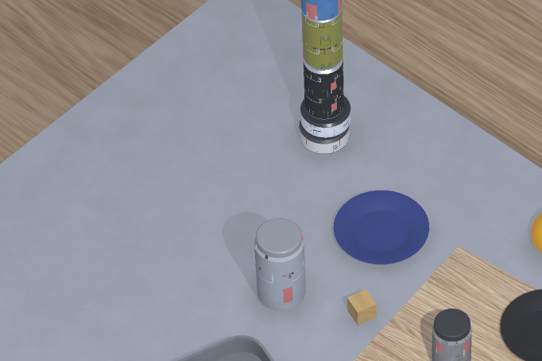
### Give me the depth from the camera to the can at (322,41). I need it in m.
5.17 m

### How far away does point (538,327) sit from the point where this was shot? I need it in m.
5.11 m

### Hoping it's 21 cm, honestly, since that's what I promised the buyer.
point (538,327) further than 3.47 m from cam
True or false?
true

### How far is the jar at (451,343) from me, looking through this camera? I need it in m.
4.98 m

